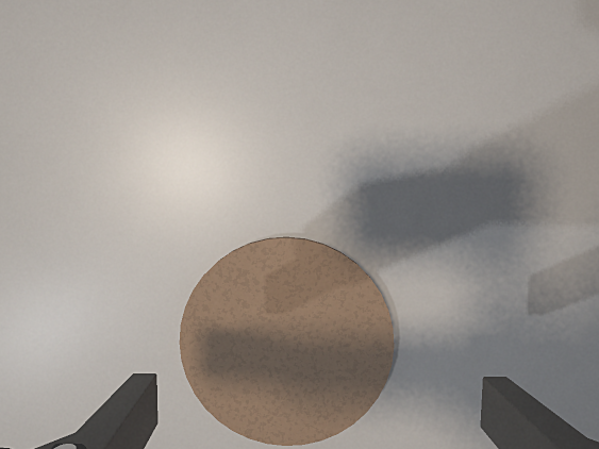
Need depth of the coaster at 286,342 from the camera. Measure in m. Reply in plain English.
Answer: Somewhere near 0.154 metres.
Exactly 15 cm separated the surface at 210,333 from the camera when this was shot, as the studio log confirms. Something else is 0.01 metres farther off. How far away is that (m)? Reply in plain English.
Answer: It works out to 0.16 metres.
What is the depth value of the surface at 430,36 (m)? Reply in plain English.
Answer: The depth is 0.143 metres.
